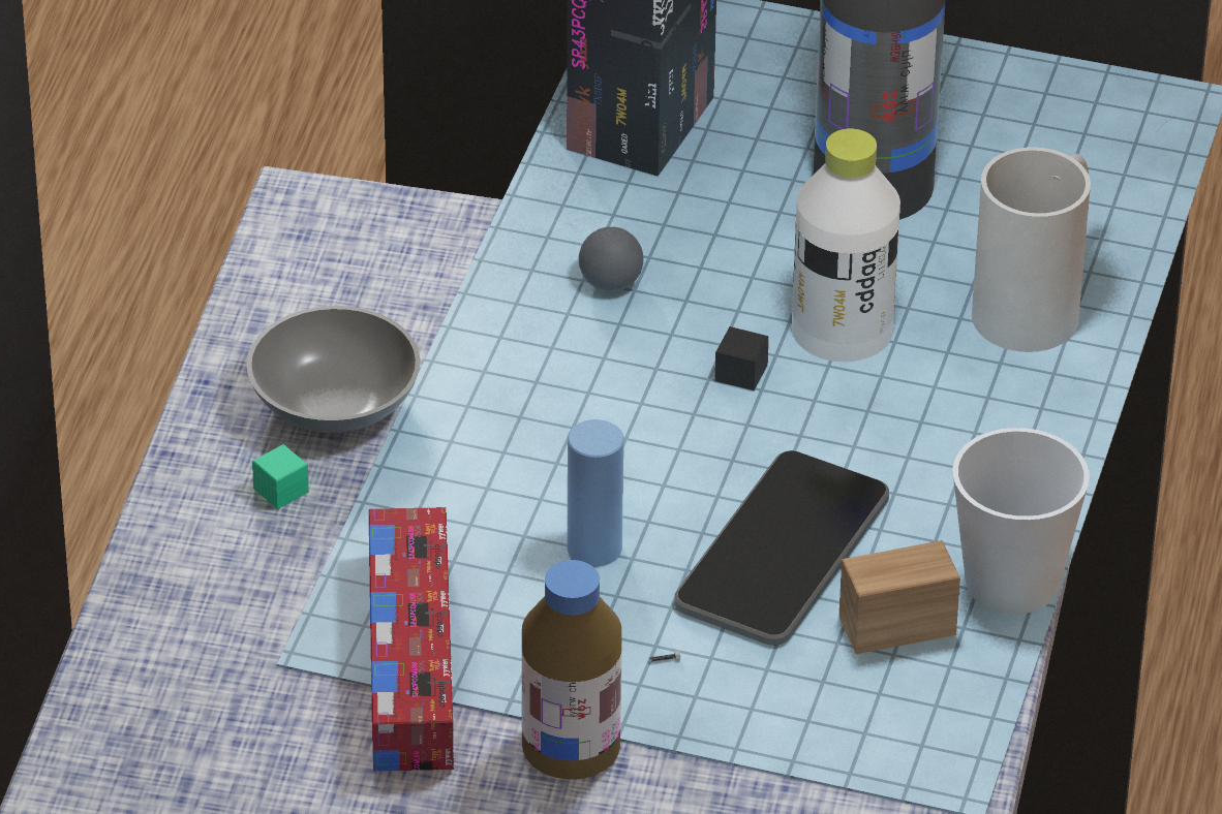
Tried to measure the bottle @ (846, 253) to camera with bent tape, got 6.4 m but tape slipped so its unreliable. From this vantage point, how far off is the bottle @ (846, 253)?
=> about 3.2 m
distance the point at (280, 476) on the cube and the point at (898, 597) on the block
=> about 0.4 m
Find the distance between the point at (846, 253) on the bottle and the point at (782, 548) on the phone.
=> about 0.2 m
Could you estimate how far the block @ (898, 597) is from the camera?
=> about 3.1 m
